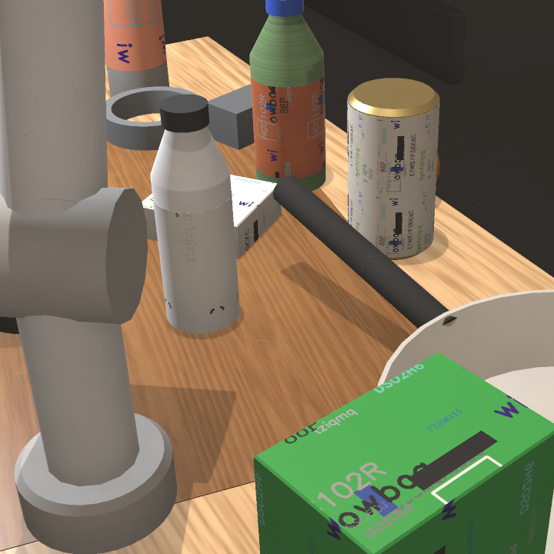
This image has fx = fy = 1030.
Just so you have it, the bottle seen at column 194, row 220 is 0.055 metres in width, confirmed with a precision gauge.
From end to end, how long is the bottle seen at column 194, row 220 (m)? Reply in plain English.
The overall length of the bottle seen at column 194, row 220 works out to 0.178 metres.

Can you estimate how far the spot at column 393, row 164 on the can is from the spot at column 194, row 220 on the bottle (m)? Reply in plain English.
As the crow flies, the spot at column 194, row 220 on the bottle to the spot at column 393, row 164 on the can is 0.175 metres.

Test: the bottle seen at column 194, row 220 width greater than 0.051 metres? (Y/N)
Y

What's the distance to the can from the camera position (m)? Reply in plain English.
The range from the camera to the can is 0.81 metres.

